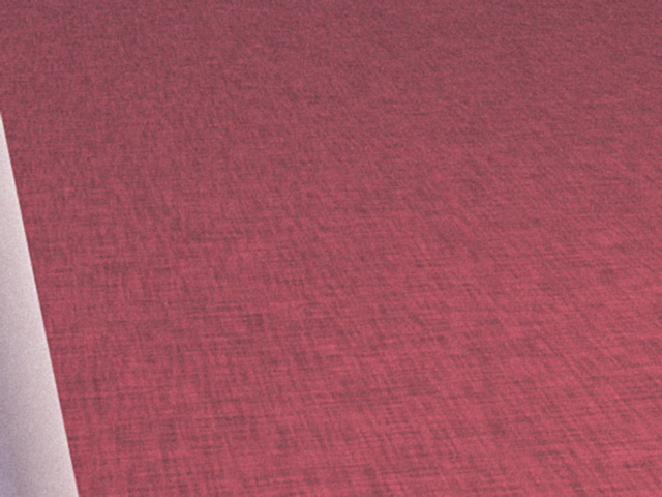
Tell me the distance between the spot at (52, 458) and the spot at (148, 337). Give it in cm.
Roughly 81.3 cm in a straight line.
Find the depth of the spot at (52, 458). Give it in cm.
Maybe 63.8 cm.
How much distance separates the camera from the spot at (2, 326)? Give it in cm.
61.2 cm, roughly.
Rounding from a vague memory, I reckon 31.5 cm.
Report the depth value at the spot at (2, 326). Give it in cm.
Estimated at 61.2 cm.
